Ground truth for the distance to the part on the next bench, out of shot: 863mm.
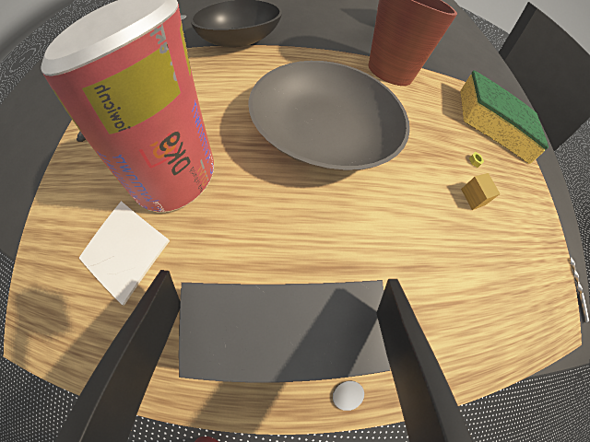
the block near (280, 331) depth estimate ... 115mm
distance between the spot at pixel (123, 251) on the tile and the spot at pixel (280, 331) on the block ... 115mm
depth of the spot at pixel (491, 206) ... 192mm
